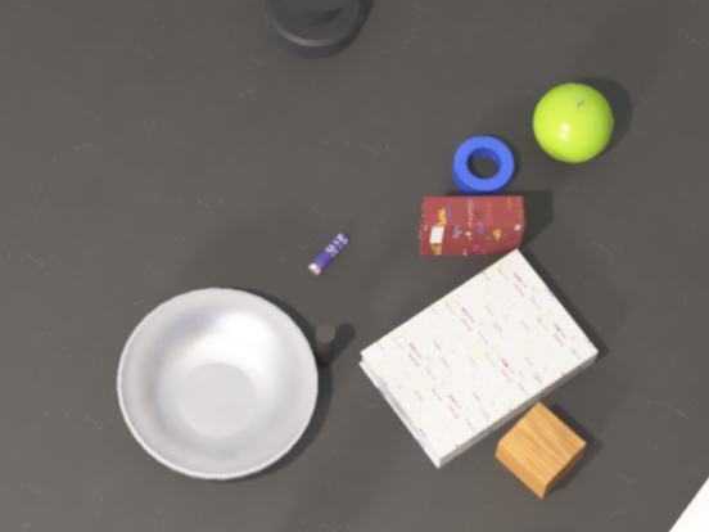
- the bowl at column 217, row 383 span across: 0.17m
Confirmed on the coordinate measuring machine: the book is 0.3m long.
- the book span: 0.3m
